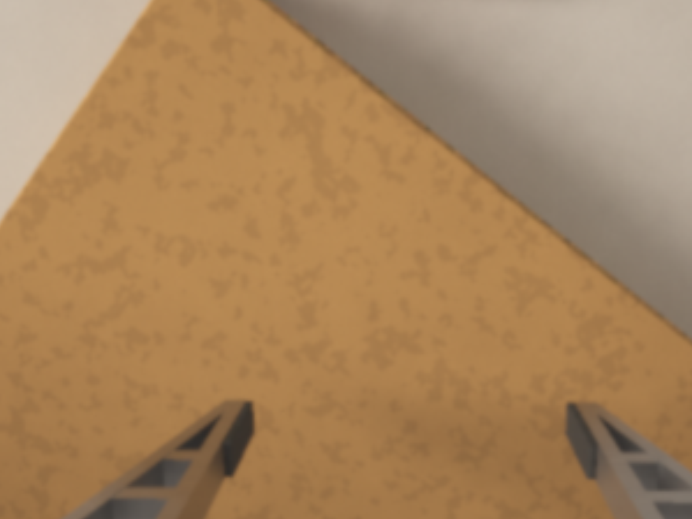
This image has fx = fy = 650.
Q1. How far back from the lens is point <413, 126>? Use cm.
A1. 13.4 cm

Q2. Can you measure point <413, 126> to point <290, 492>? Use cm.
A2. 9 cm

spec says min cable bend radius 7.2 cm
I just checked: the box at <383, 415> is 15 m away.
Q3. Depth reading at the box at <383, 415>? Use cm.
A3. About 15.2 cm, going by the photo. Is 15 m a typo?

